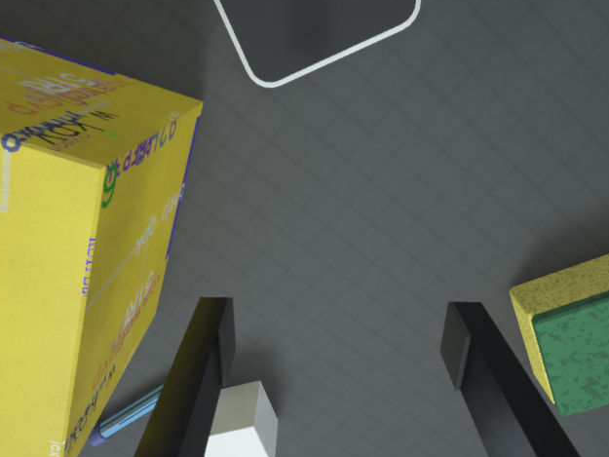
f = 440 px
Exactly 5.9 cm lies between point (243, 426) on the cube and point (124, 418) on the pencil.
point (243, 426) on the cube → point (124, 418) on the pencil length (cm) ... 5.9
